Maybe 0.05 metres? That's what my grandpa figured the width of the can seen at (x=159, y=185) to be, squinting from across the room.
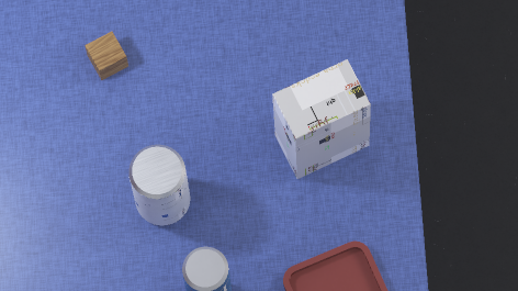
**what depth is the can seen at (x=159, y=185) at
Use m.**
3.27

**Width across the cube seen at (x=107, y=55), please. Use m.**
0.04

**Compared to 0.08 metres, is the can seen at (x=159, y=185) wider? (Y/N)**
N

